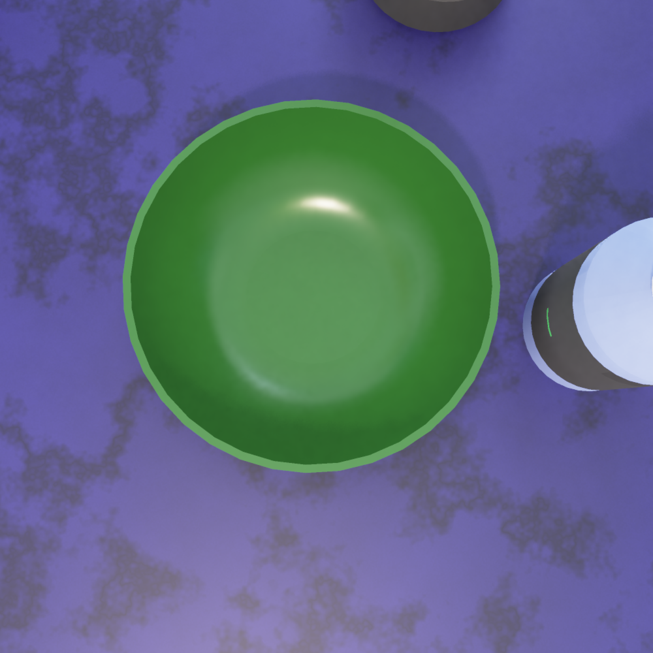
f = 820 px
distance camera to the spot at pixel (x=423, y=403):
32.2 cm.
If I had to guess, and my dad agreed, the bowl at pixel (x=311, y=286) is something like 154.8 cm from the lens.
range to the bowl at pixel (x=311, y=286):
35.4 cm.
